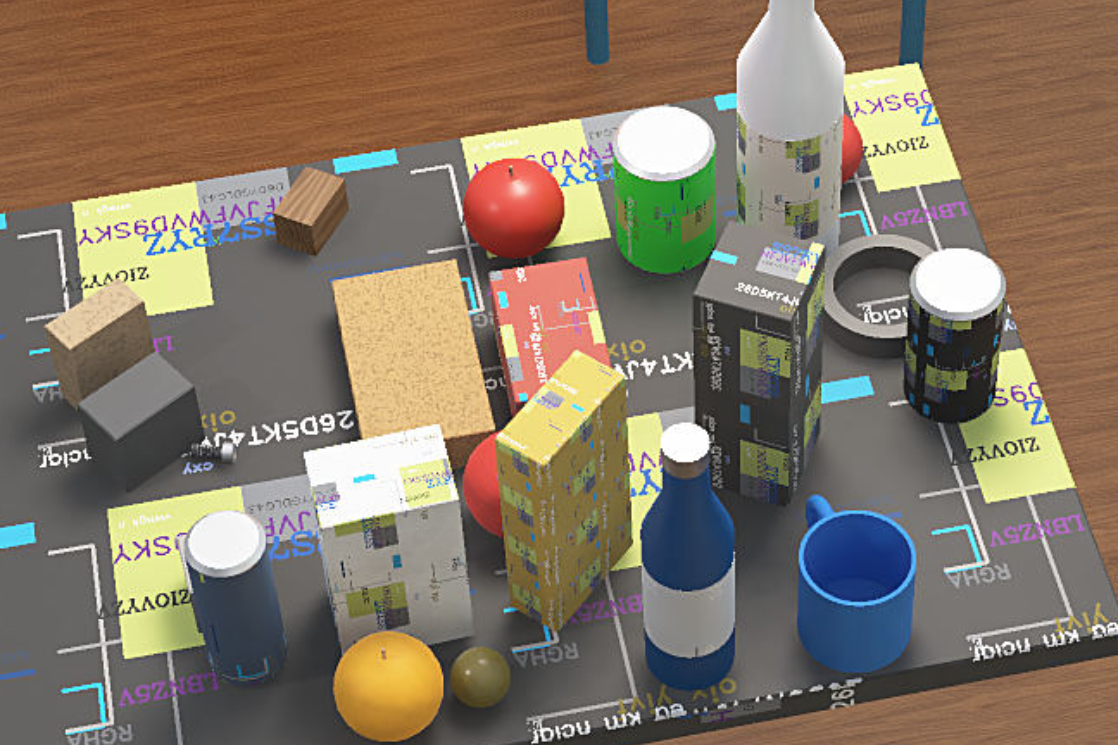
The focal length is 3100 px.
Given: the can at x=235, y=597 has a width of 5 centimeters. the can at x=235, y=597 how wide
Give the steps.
Physical size ≈ 5.0 cm (from the question)
No estimate is needed, so the answer is 5.0 cm.
